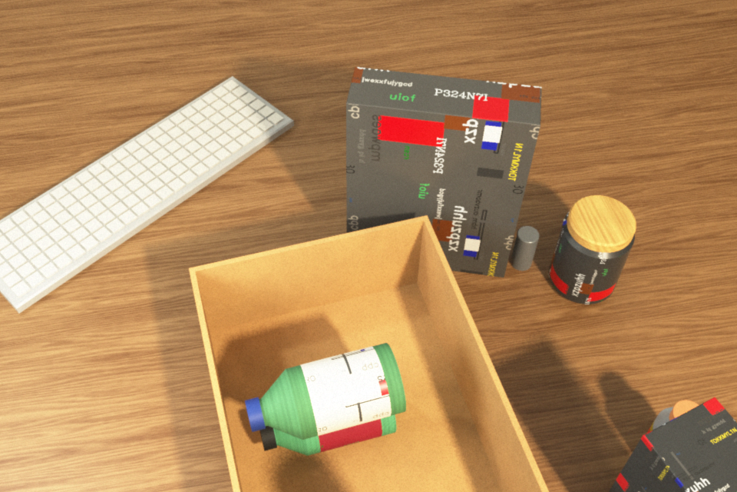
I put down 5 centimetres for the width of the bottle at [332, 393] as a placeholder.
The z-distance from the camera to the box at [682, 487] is 65 centimetres.
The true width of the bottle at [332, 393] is 7 centimetres.
